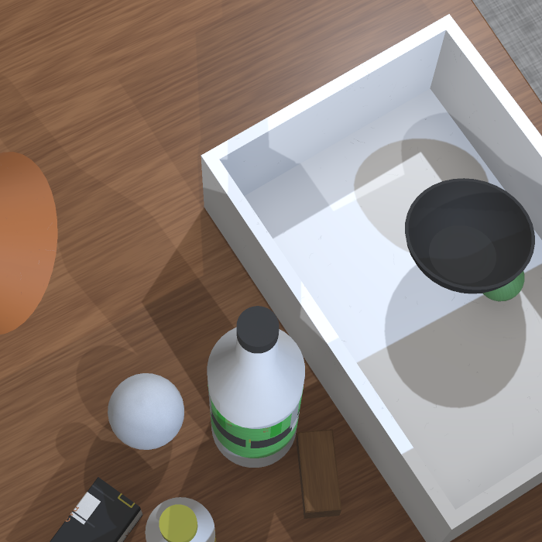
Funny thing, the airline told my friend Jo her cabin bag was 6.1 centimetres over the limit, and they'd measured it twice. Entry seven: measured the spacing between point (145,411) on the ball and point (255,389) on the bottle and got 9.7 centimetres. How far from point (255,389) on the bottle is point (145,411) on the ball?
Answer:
9.7 centimetres
